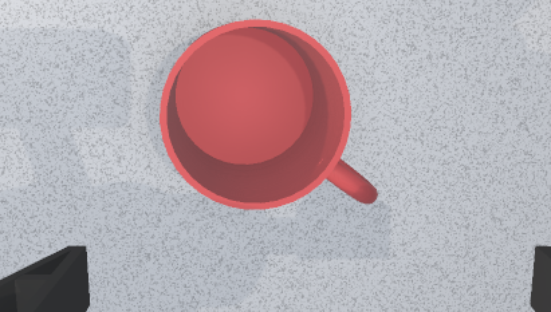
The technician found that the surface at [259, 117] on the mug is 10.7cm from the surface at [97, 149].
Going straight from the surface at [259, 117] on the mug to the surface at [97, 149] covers 10.7cm.
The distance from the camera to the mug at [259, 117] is 41.7cm.
